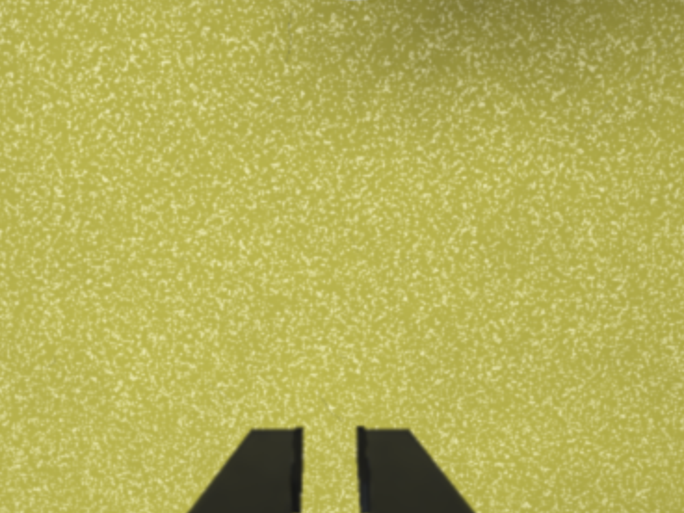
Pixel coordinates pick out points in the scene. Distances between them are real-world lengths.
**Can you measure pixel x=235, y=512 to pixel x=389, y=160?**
Approx. 0.24 m

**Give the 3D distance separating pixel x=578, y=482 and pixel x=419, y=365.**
Approx. 0.1 m

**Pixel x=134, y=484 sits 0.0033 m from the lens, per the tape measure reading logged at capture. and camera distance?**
About 0.38 m, going by the photo. Is 0.0033 m a typo?

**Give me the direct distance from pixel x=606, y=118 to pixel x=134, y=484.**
Approx. 0.27 m

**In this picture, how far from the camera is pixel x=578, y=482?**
Approx. 0.38 m

